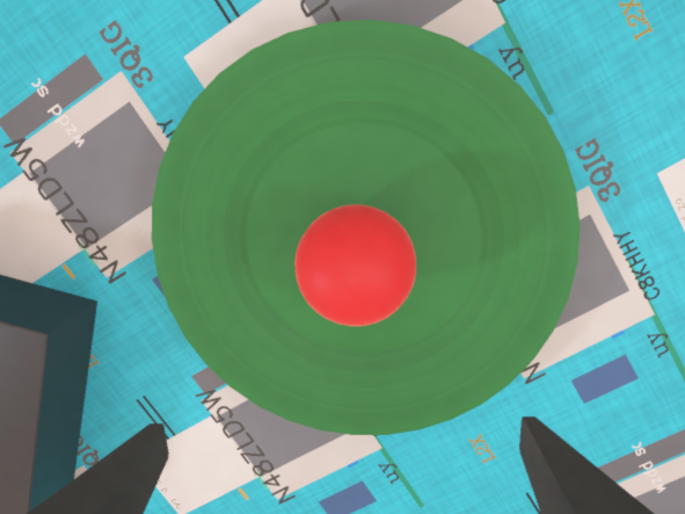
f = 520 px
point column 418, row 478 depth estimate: 36.7 cm
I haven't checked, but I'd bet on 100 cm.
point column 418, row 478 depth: 36.7 cm
